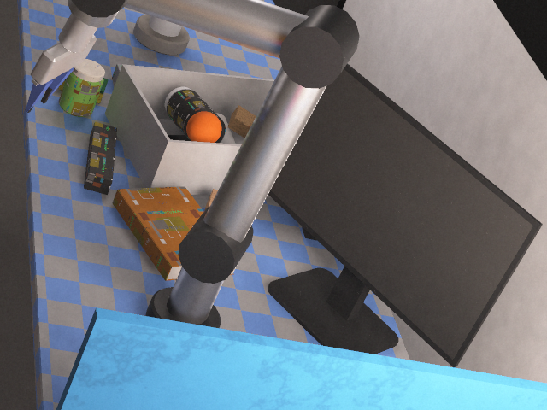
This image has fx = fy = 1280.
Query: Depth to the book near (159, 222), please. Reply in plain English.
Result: It's about 2.31 m away.
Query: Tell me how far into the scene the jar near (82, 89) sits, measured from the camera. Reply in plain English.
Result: About 2.51 m from the camera.
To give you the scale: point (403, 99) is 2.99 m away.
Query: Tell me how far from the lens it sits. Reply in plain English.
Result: 2.99 m, going by the figure you gave.
